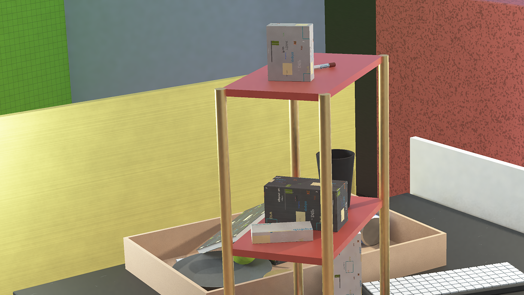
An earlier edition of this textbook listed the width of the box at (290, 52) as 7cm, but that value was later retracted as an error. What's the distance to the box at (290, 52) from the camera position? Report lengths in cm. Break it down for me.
True size ≈ 7.5 cm
Opposite edges: (267, 53), (313, 52)
Size in the image = √((313 − 267)² + (53 − 52)²) = 46 px
Focal length ≈ 1140 px
Distance from the camera = focal length × true size ÷ size in the image = 1140 × 7.5 ÷ 46 = 185.9 cm
